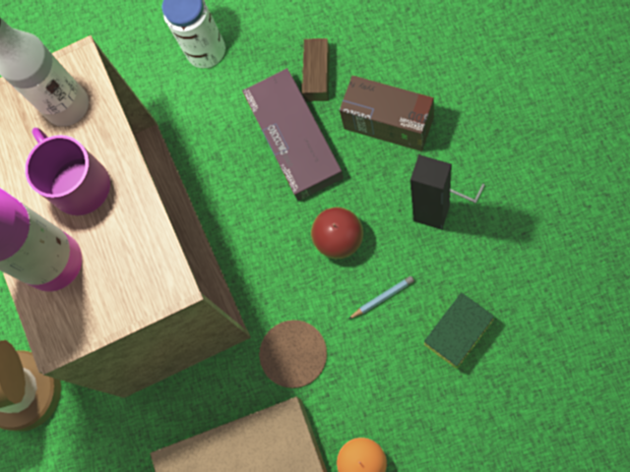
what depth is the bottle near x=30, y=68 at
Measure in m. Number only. 1.027
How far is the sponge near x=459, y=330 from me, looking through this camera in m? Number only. 1.294
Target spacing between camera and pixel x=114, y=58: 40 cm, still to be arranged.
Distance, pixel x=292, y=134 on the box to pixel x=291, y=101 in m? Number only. 0.054
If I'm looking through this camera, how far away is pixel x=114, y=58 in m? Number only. 1.516
